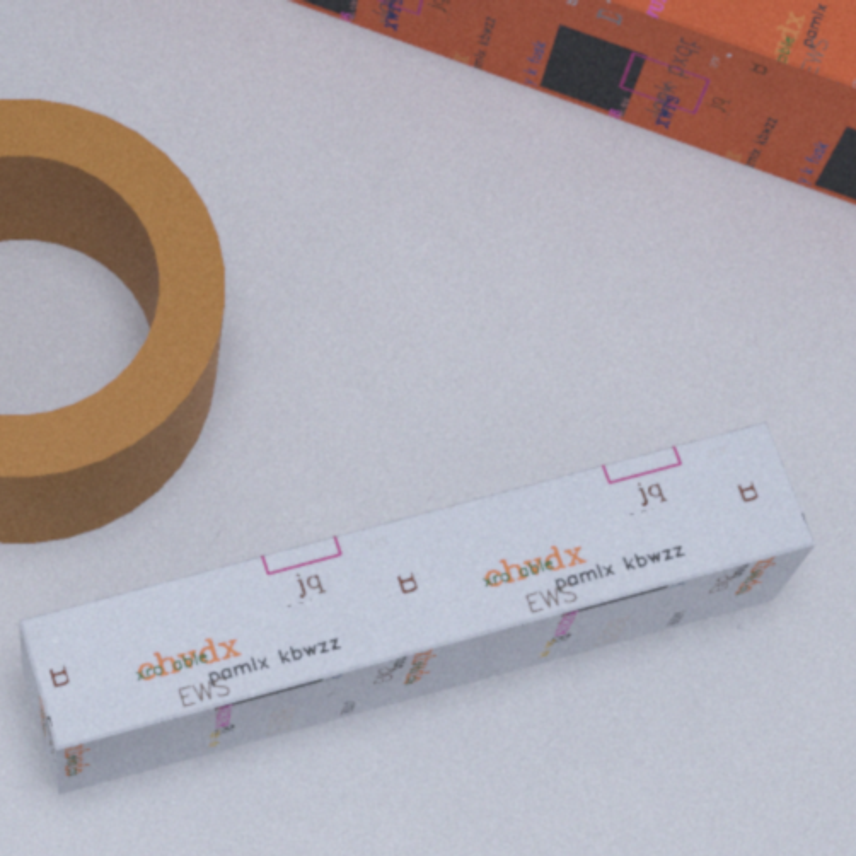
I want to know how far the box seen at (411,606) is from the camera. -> Roughly 64.1 centimeters.
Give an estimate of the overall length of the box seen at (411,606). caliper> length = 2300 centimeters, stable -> I think there's been a mix-up: it looks like 20.5 centimeters, not 2300 centimeters.
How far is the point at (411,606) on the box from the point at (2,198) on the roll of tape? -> ~16.6 centimeters
